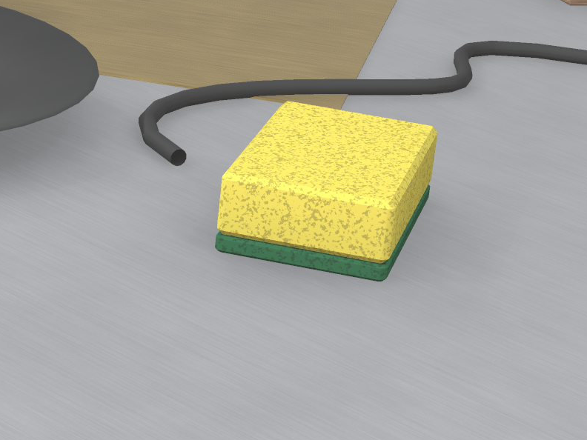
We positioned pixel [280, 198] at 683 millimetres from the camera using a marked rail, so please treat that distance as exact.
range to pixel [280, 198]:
683 millimetres
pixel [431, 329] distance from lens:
654 millimetres
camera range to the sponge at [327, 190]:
681 millimetres
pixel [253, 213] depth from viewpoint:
687 millimetres
